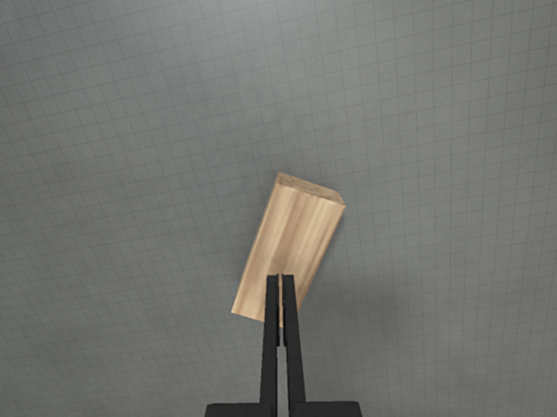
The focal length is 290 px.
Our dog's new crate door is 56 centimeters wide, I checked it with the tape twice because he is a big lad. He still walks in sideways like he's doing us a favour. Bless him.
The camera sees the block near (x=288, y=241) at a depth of 14 centimeters.
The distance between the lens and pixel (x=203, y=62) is 14 centimeters.
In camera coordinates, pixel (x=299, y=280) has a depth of 15 centimeters.
